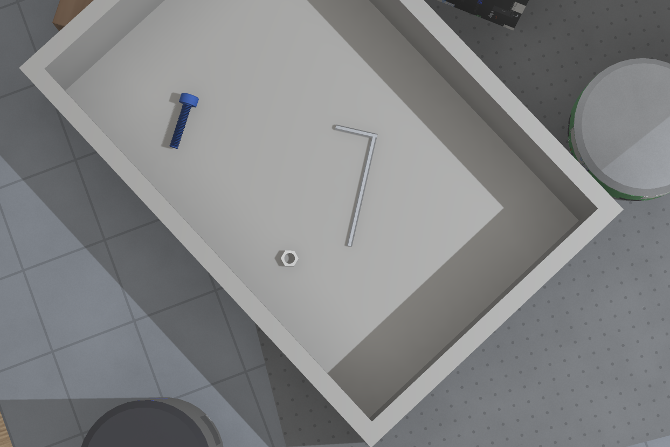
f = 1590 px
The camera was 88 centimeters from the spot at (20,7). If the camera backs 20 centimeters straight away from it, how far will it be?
Going by the figure you gave, it's 108 centimeters.

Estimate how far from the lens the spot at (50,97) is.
It's 80.8 centimeters away.

